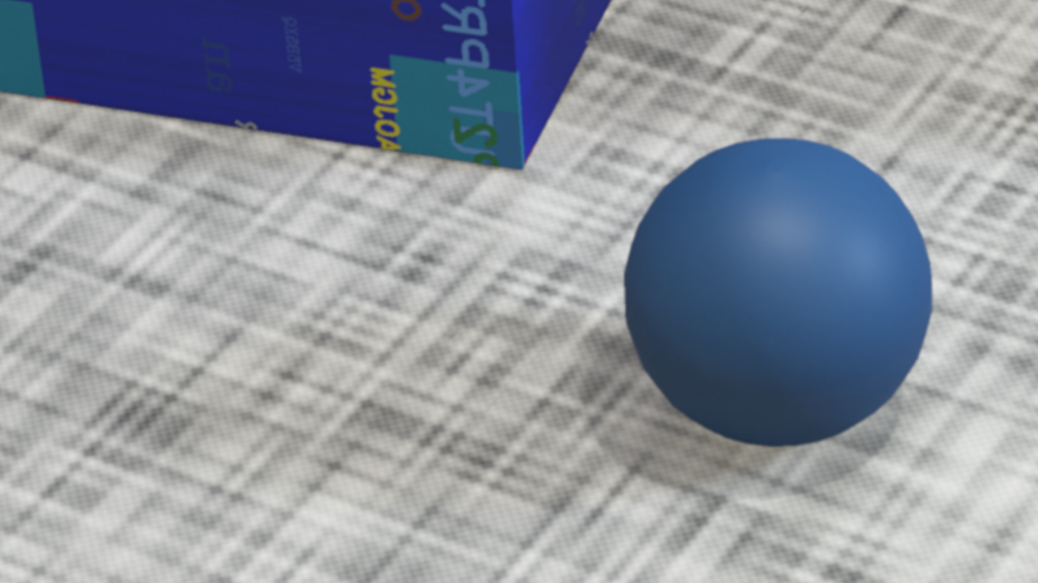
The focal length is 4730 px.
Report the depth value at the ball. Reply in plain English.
Somewhere near 63.3cm.
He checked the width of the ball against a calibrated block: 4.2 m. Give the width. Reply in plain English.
That 4.2 m doesn't fit this picture. I'd estimate 4.2cm.
